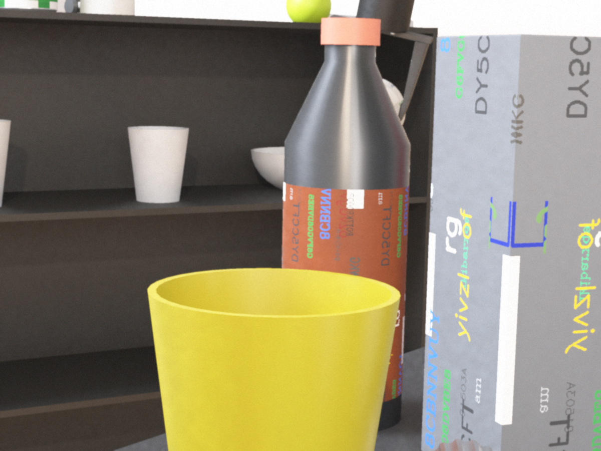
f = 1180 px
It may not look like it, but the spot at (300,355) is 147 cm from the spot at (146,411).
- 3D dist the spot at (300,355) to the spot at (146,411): 147 cm
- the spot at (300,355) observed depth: 47 cm
